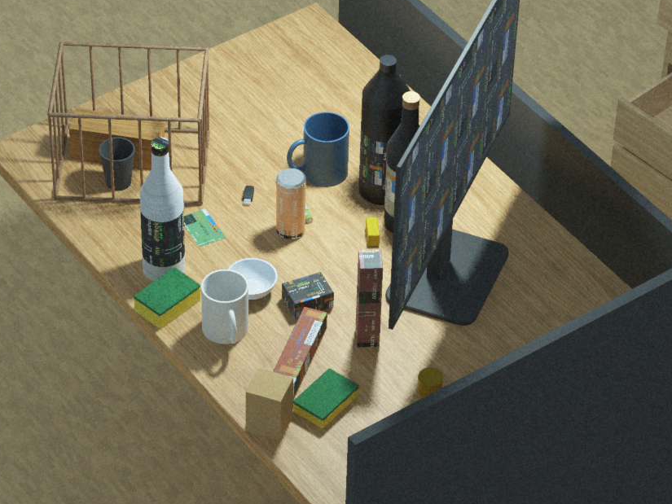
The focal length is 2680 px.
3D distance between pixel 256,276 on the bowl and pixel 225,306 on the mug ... 0.19 m.
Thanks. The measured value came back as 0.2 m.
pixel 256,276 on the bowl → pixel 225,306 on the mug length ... 0.2 m.
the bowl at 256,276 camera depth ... 5.07 m.
